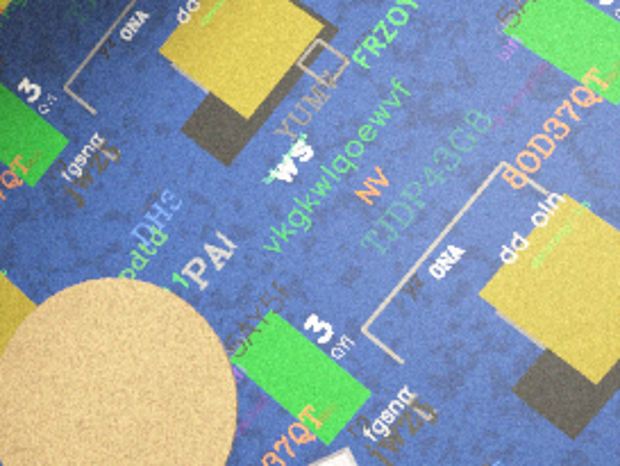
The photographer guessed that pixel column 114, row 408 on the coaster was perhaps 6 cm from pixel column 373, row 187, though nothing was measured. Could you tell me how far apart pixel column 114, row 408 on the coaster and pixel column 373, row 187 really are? 13 cm
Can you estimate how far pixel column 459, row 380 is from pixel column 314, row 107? 12 cm
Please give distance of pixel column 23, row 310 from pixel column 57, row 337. 2 cm
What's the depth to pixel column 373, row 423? 29 cm
